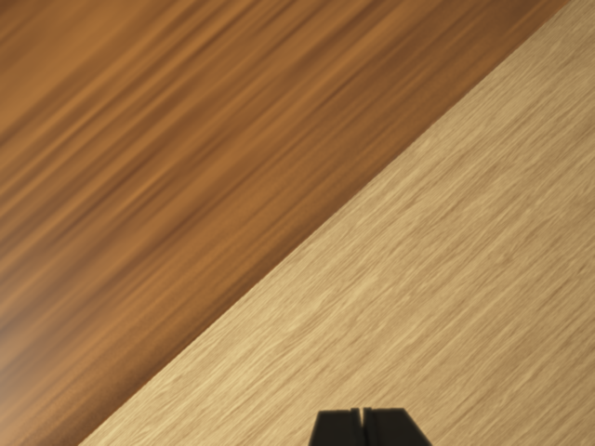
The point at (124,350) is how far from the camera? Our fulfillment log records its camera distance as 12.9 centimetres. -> 12.9 centimetres
